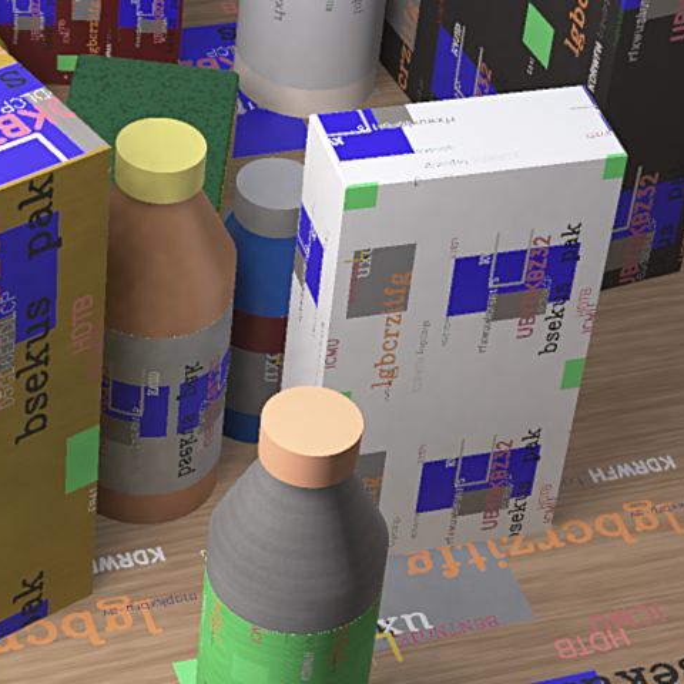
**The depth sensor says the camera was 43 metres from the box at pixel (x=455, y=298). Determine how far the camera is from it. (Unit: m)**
43 metres can't be right. It looks like about 0.864 metres.

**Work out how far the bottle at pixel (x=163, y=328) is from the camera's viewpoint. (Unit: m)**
0.879 metres

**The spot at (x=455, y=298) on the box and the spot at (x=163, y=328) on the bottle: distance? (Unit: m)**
0.1 metres

